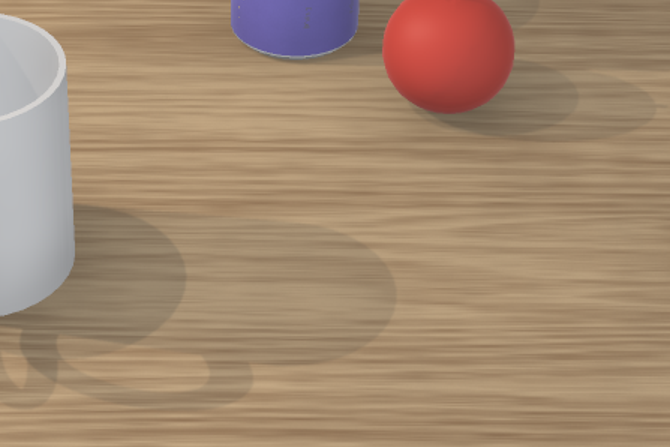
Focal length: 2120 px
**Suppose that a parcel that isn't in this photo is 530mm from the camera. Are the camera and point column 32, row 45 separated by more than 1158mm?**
no

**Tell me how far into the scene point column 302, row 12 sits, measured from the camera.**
1051mm

